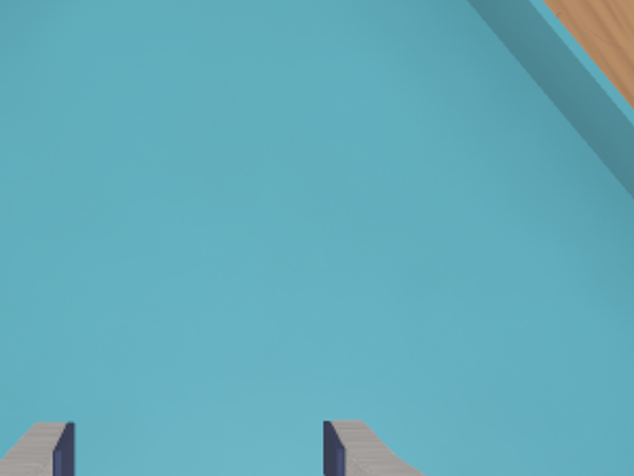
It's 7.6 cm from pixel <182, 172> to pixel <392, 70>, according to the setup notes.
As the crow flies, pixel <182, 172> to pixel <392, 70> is 7.6 cm.
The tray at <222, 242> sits 23.2 cm from the camera.
